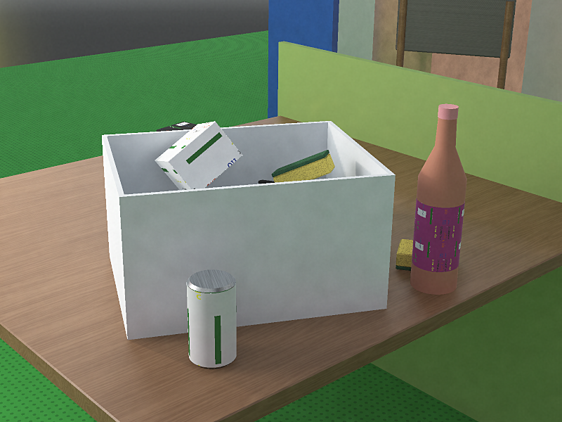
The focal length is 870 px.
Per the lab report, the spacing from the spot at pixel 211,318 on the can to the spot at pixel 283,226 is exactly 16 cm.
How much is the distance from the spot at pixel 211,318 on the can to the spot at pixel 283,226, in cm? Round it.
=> 16 cm
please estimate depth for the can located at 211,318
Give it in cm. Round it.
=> That's 99 cm.
